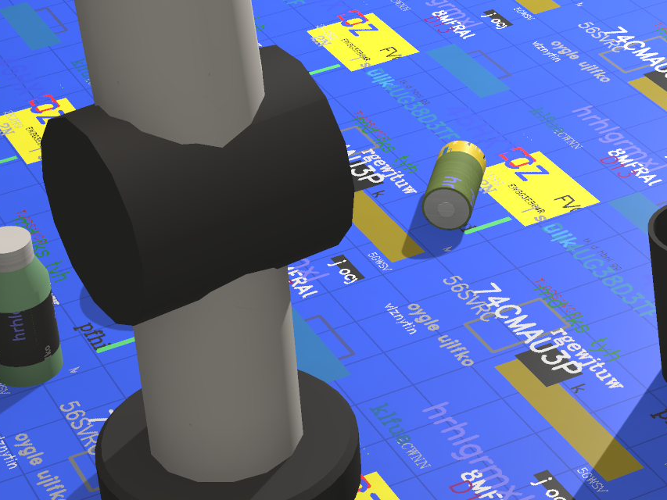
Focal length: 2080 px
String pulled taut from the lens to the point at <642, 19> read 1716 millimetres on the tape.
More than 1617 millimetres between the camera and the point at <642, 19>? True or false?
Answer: True
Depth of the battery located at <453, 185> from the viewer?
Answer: 1446 millimetres
